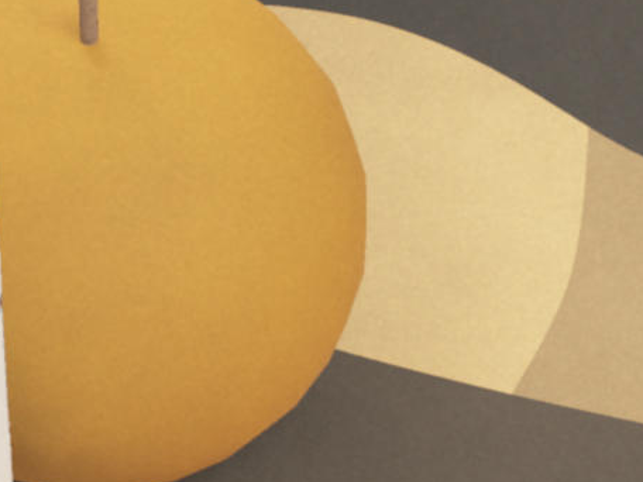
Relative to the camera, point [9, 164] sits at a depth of 18 inches.
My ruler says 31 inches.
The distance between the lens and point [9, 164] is 31 inches.
